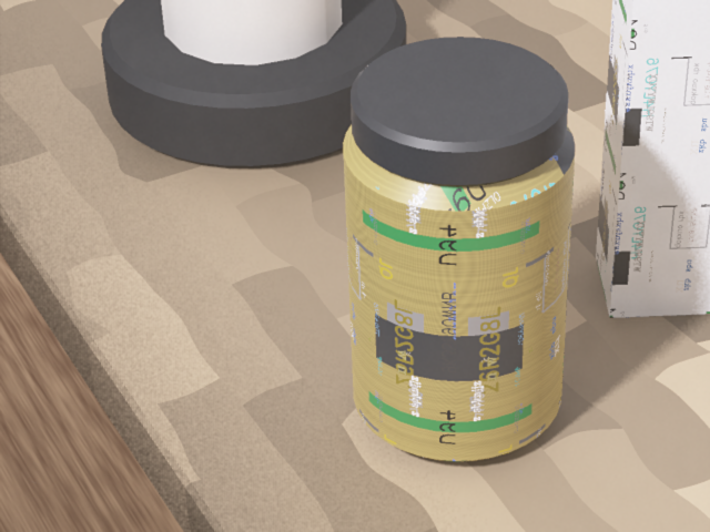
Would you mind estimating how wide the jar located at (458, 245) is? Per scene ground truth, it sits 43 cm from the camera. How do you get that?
Distance from the camera = 43.0 cm (from the question)
Edges: (347, 249), (569, 249)
Apparent size = 569 − 347 = 222 px
Focal length ≈ 1710 px
True size = distance from the camera × apparent size ÷ focal length = 43.0 × 222 ÷ 1710 = 5.6 cm
